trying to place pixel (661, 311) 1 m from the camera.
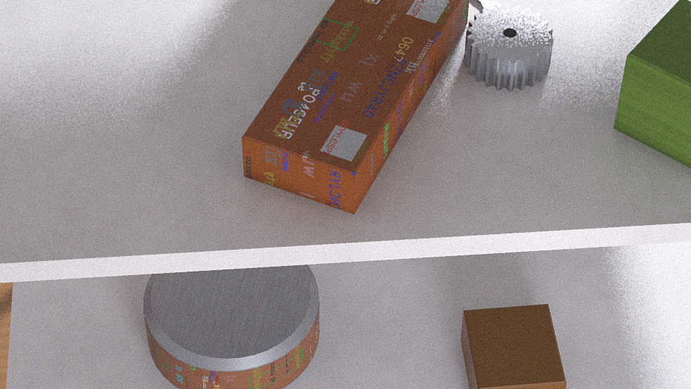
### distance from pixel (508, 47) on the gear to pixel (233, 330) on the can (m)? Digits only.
0.199

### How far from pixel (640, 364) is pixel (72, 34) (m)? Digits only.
0.32

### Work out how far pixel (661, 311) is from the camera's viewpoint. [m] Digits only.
0.834

